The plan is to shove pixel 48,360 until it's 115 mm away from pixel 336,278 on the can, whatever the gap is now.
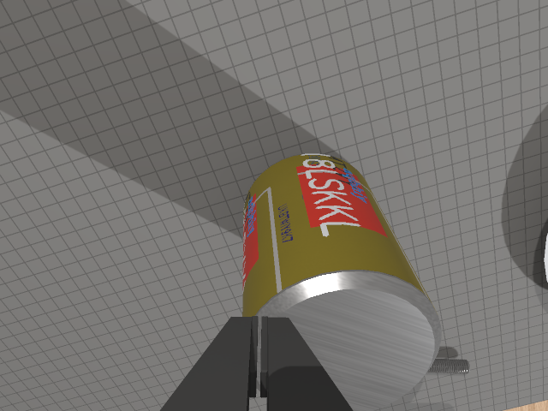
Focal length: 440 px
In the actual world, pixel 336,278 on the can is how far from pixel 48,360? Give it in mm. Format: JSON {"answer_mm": 249}
